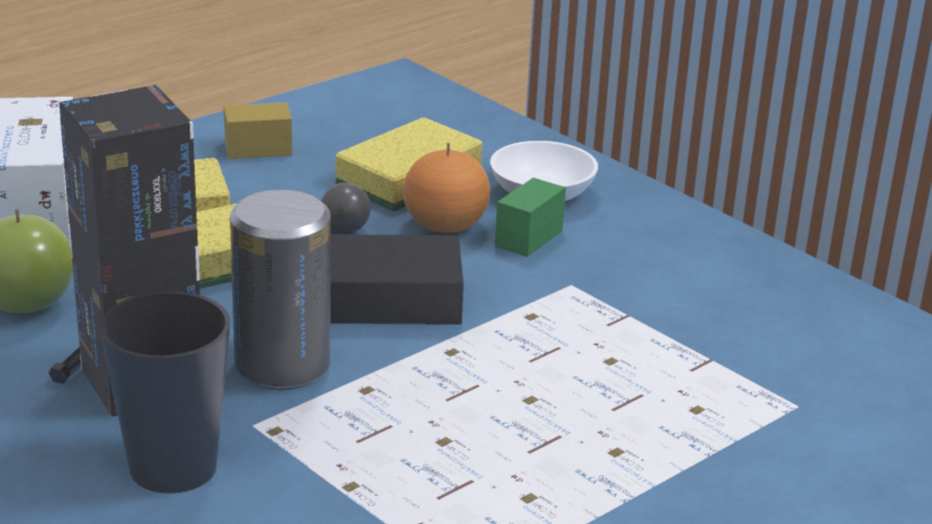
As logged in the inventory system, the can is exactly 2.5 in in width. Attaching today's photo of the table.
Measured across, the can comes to 2.5 in.
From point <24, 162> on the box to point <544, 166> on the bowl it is 16.9 in.
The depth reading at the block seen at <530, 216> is 50.7 in.
